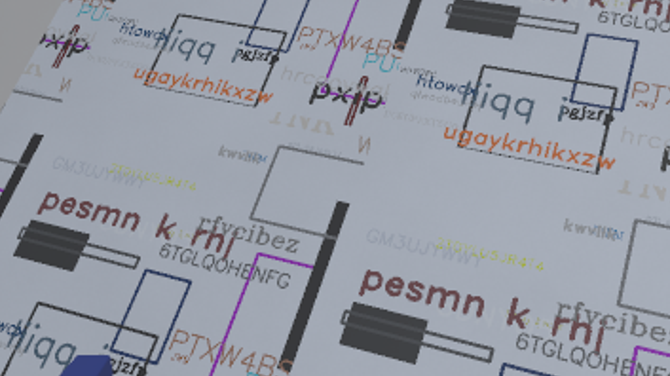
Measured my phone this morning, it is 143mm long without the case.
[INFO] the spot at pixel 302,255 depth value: 190mm
